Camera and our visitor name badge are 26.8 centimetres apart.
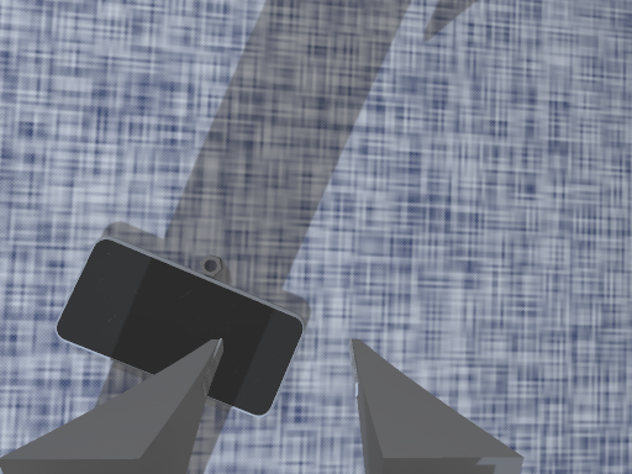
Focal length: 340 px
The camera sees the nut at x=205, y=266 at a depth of 23.1 centimetres.
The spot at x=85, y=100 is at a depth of 23.2 centimetres.
